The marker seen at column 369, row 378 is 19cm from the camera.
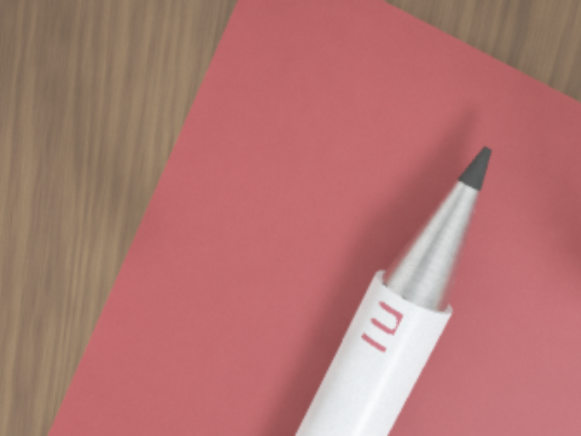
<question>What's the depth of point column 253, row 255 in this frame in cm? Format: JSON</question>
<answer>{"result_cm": 22}</answer>
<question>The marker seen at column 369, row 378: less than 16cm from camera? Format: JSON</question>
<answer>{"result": false}</answer>
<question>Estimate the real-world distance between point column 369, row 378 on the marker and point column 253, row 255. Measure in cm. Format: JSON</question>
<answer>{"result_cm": 5}</answer>
